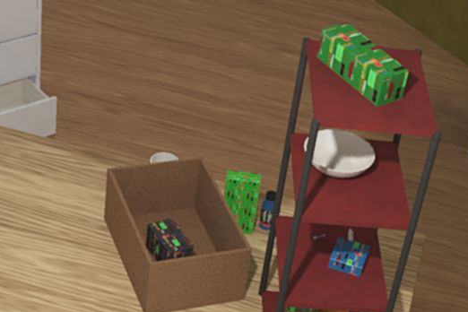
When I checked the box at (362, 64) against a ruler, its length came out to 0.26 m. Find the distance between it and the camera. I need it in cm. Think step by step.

Actual span = 26.0 cm (given)
Endpoints: (321, 32), (402, 95)
Span in the image = sqrt((402 - 321)**2 + (95 - 32)**2) = 103 px
Focal length ~ 1240 px
Distance = focal length * actual span / span in the image = 1240 * 26.0 / 103 = 313.0 cm
